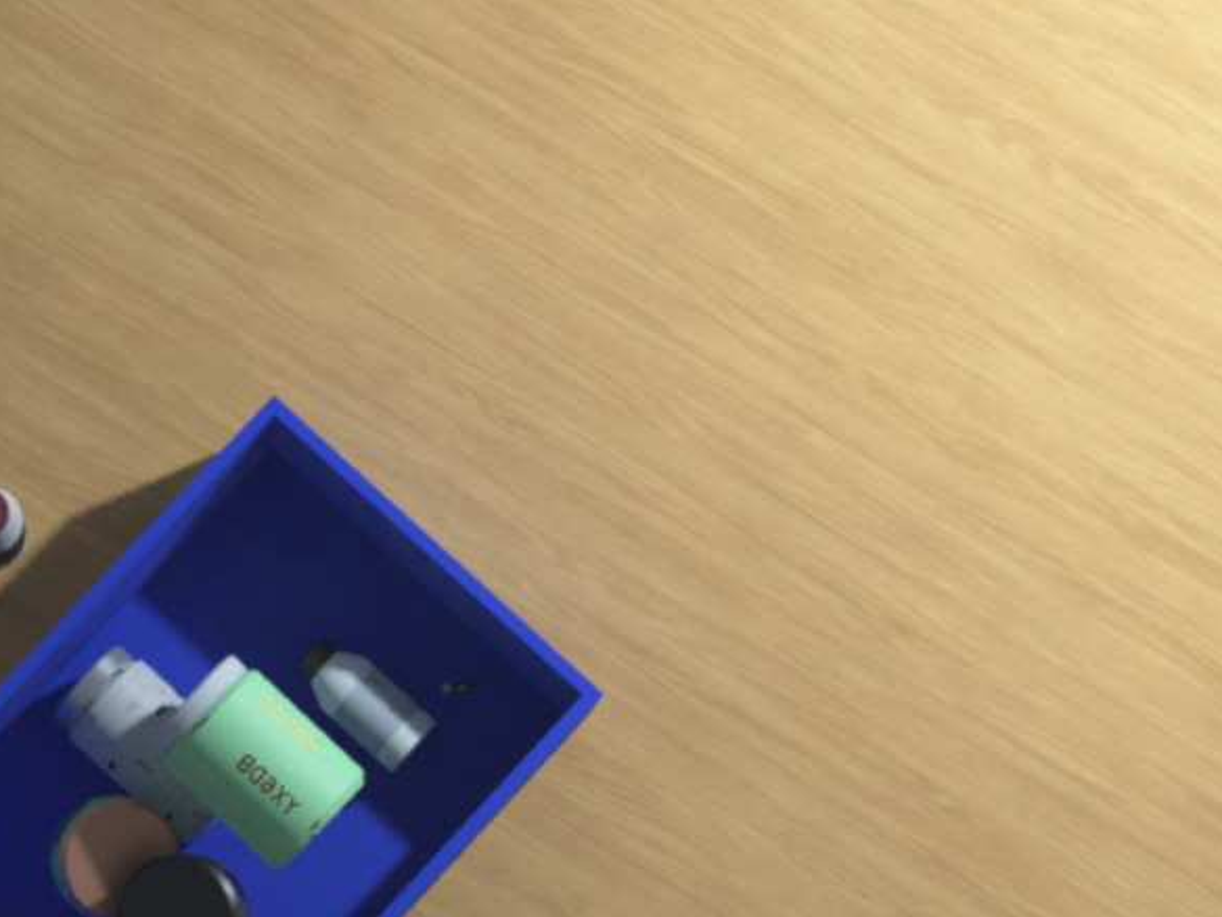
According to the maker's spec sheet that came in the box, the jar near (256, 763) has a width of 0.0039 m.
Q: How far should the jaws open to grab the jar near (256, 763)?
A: 0.0039 m can't be right. It looks like about 0.09 m.
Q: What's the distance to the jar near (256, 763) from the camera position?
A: 2.73 m
